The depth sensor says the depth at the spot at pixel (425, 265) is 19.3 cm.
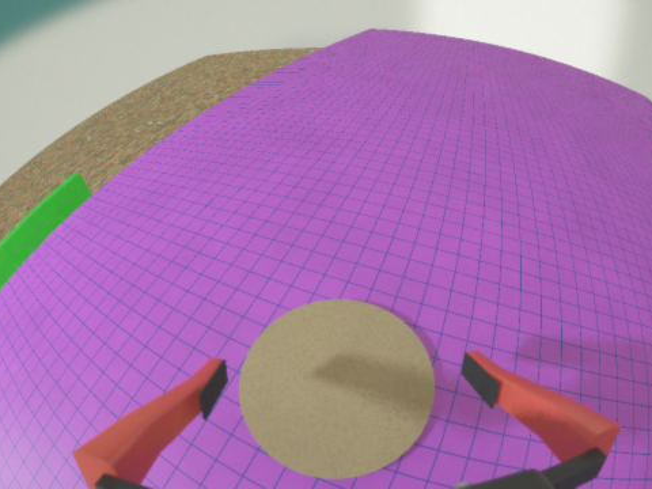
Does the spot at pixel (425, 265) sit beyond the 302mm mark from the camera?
No.
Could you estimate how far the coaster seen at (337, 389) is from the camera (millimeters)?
About 139mm.
